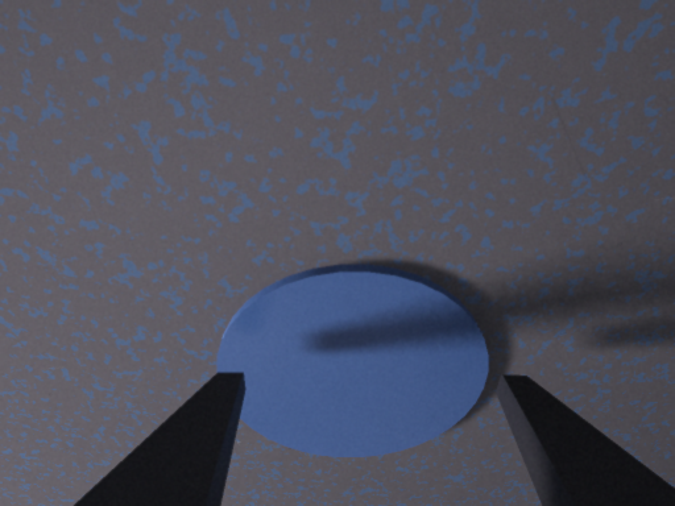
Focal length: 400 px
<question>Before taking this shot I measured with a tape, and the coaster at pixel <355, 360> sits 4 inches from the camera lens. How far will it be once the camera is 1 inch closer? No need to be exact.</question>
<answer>3 inches</answer>
